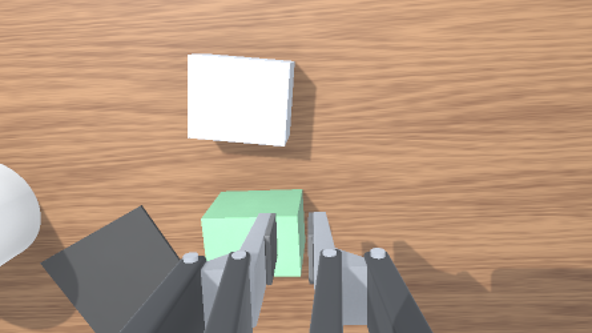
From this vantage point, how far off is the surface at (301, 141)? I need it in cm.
Its depth is about 28 centimetres.

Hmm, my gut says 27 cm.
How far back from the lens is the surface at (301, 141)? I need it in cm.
Somewhere near 28 centimetres.

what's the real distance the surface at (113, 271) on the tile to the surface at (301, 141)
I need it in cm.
Roughly 18 centimetres.

